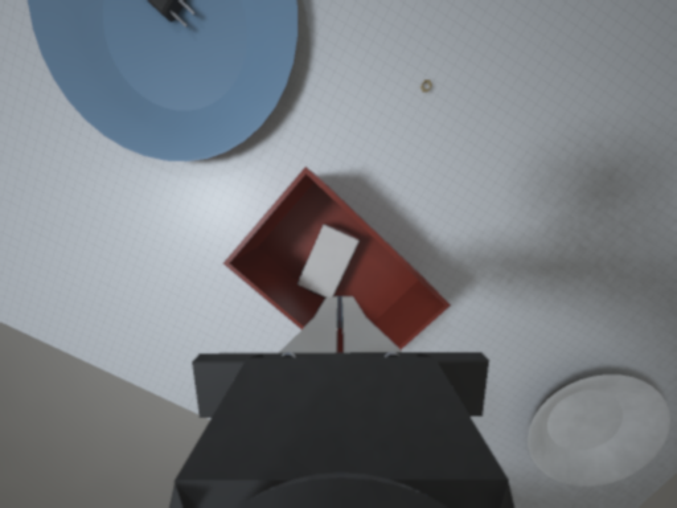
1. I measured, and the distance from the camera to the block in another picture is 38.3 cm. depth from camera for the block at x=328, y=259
About 26.6 cm.
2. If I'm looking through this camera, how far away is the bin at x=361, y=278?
About 29.7 cm.
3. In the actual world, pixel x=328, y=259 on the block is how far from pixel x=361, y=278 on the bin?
About 5.3 cm.
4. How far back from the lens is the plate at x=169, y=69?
About 25.4 cm.
